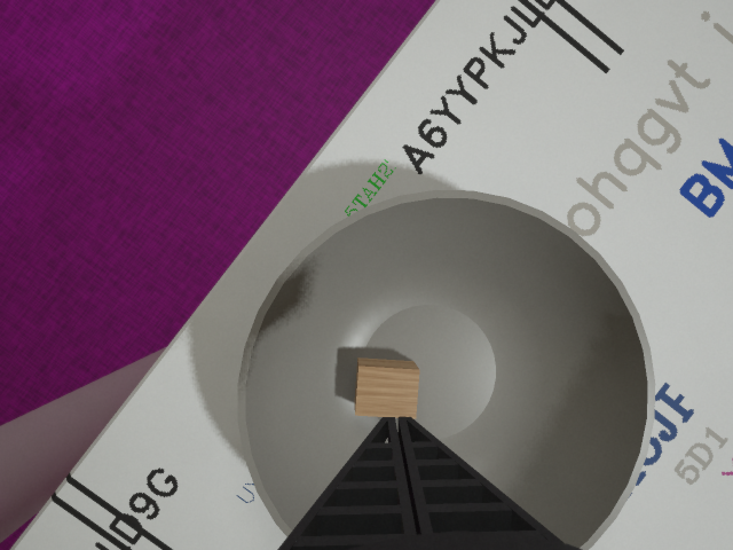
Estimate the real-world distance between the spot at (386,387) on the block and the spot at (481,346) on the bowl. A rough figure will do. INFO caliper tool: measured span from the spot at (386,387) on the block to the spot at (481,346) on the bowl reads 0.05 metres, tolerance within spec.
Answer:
The stated value is 0.05 metres.
